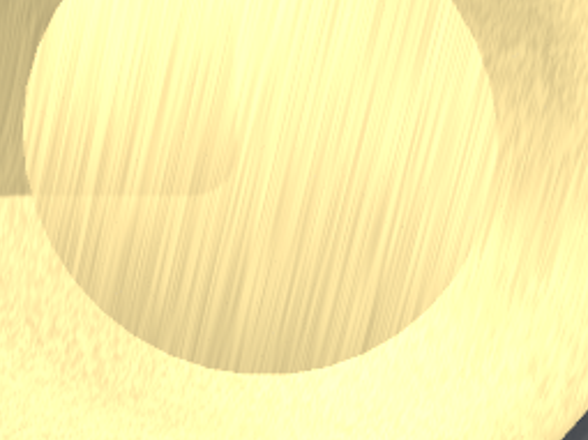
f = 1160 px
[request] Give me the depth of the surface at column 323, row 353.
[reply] 37.7 centimetres
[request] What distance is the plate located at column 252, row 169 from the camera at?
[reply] 37.1 centimetres
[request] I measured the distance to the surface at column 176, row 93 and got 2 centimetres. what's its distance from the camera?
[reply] That 2 centimetres doesn't fit this picture. I'd estimate 37 centimetres.
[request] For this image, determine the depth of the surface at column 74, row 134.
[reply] 37.6 centimetres
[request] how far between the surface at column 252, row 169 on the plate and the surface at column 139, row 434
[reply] 9.3 centimetres
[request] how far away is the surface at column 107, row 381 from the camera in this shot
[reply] 38.1 centimetres
